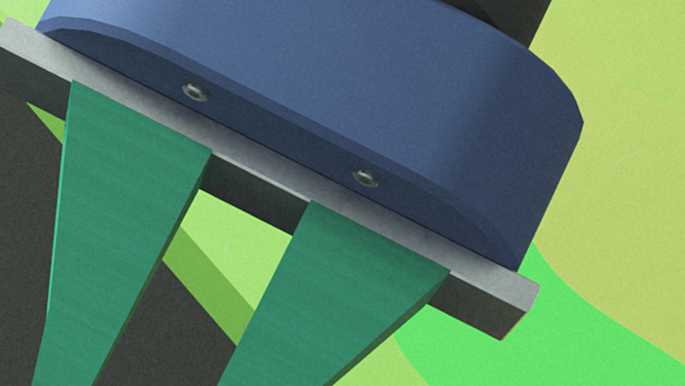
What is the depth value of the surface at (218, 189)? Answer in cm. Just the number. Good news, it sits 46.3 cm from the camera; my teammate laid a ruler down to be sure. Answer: 46.3
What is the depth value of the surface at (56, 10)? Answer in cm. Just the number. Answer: 44.5
